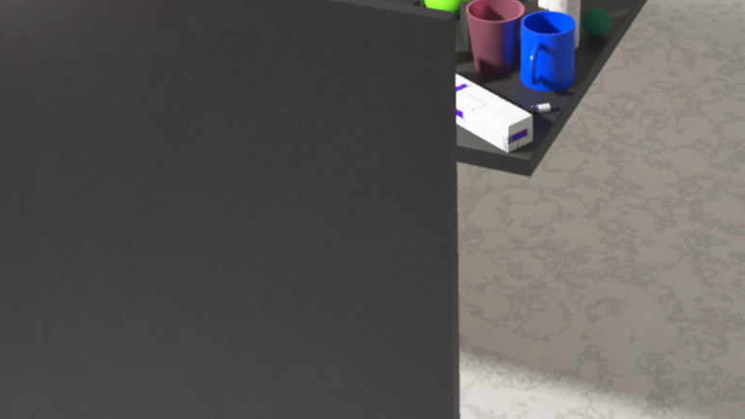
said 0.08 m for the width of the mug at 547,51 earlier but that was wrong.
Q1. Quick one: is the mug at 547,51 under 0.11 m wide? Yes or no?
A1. yes

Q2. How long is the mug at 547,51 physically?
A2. 0.12 m

